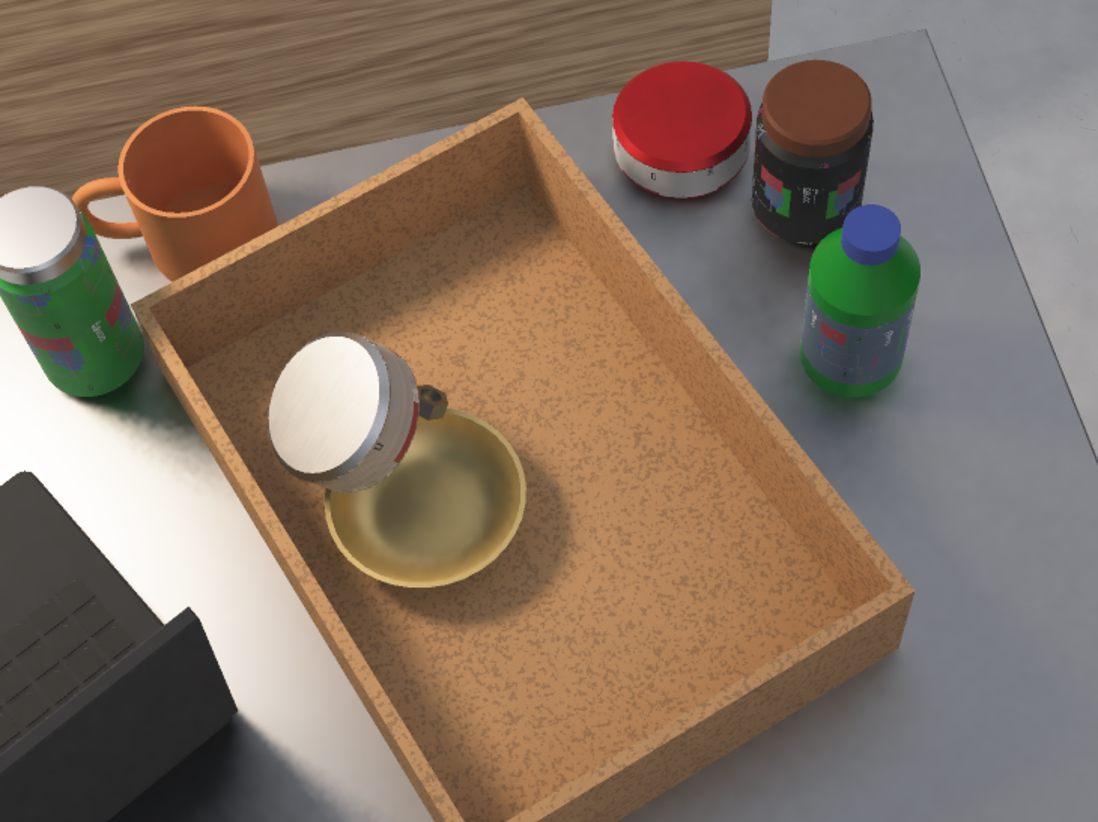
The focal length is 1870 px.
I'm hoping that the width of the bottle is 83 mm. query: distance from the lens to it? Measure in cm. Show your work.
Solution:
True size ~ 5.7 cm
Edge pixels: (806, 290), (911, 311)
Apparent size = sqrt((911 - 806)**2 + (311 - 290)**2) = 107 px
Depth = focal length * true size / apparent size = 1870 * 5.7 / 107 = 99.6 cm
